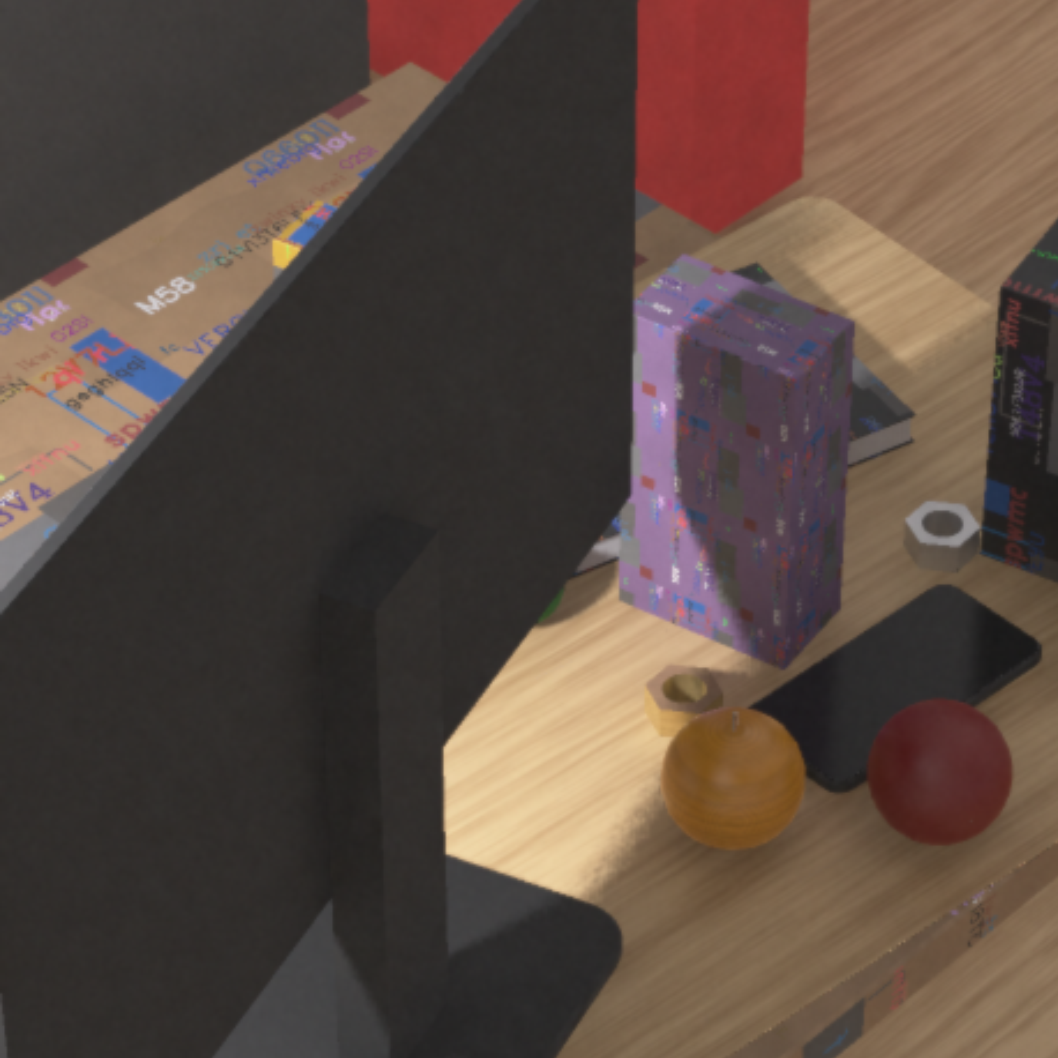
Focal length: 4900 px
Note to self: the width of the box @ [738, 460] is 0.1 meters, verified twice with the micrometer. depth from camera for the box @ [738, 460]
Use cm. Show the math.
Actual span = 10.0 cm (as stated)
Edges: (633, 455), (847, 469)
Apparent span = sqrt((847 - 633)^2 + (469 - 455)^2) = 214 px
Distance = focal length * actual span / apparent span = 4900 * 10.0 / 214 = 229.0 cm
